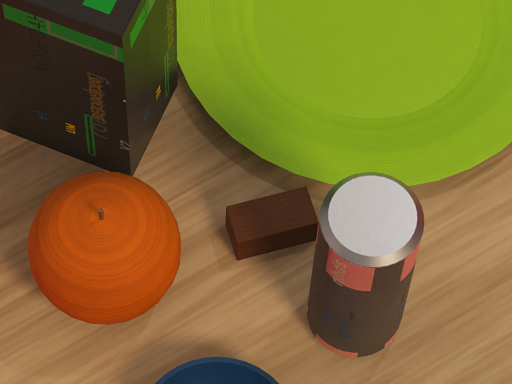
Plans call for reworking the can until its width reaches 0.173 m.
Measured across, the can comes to 0.052 m.
